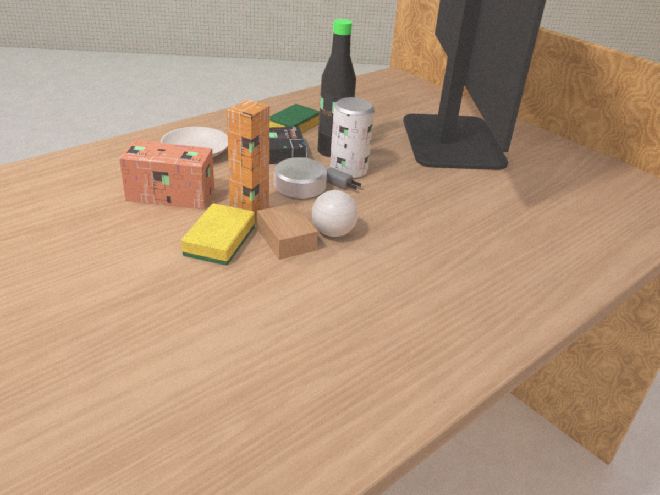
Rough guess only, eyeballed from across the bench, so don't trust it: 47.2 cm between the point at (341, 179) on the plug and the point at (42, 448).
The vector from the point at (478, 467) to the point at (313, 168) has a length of 84.2 cm.
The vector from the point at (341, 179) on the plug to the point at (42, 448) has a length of 60 cm.
